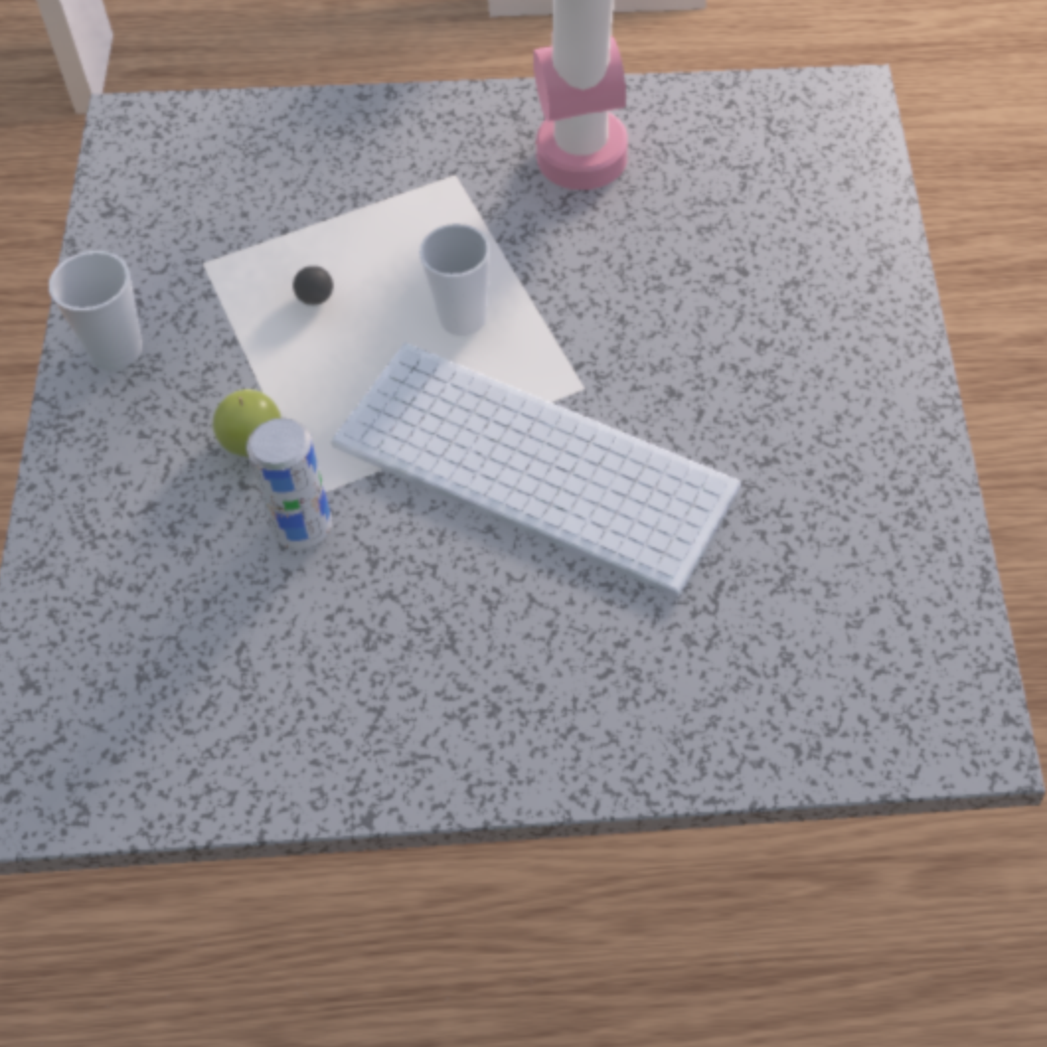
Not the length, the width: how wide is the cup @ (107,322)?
7 cm.
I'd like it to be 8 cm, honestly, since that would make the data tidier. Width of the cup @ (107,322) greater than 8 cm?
Nope.
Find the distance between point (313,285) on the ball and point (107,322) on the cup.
20 cm.
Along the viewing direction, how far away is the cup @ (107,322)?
161 cm.
